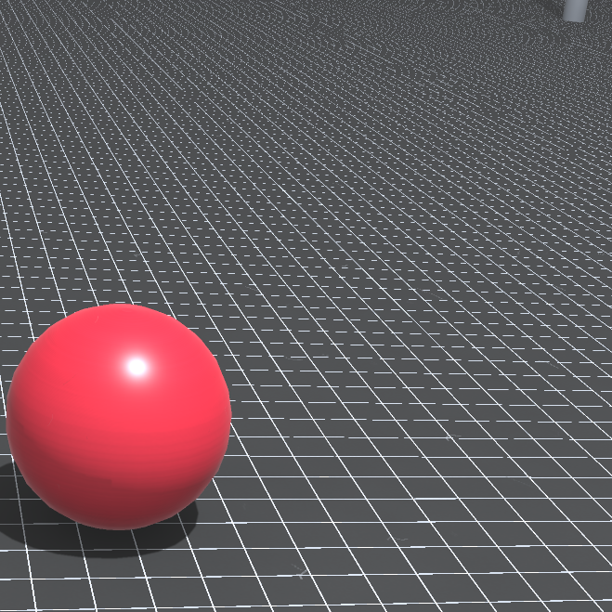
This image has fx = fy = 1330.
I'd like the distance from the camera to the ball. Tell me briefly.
It's about 305 millimetres away.
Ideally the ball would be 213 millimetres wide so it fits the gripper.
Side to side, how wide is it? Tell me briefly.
Somewhere near 54 millimetres.
